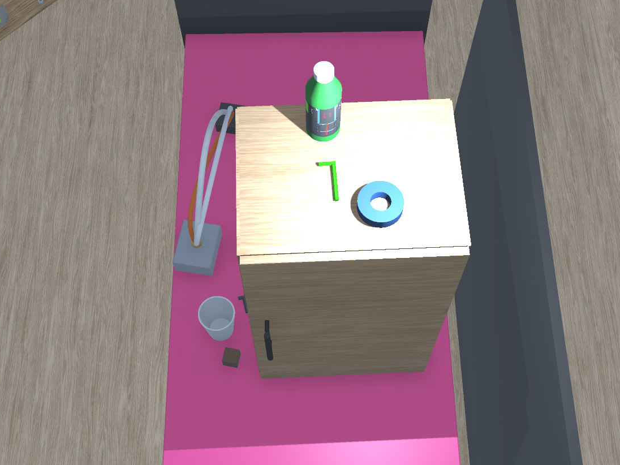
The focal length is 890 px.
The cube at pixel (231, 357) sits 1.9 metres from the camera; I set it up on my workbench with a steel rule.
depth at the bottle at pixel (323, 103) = 1.34 metres.
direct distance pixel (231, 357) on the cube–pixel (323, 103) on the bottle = 0.75 metres.
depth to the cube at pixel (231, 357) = 1.9 metres.
